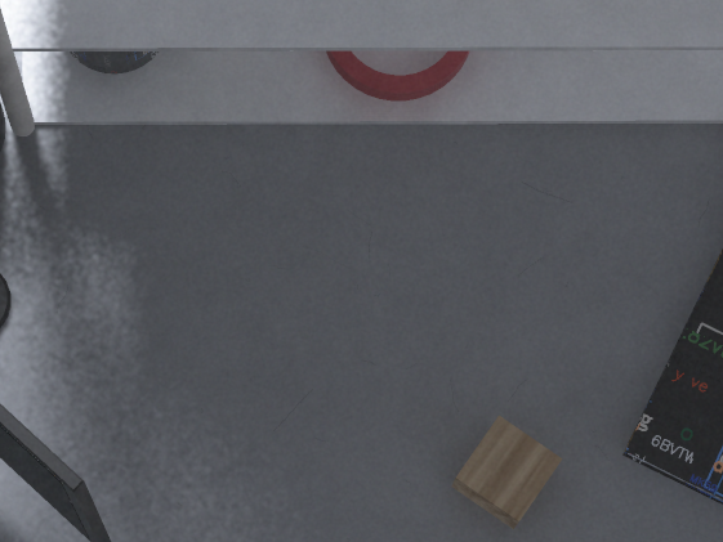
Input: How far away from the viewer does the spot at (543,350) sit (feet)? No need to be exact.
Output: I'd estimate 7 ft.
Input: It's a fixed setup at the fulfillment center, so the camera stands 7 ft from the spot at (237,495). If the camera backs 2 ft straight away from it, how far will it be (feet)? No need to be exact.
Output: That comes to 9 ft.
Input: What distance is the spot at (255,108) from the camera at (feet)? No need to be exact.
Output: 7 ft from the camera.
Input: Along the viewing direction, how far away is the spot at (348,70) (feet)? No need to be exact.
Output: That's 7 ft.
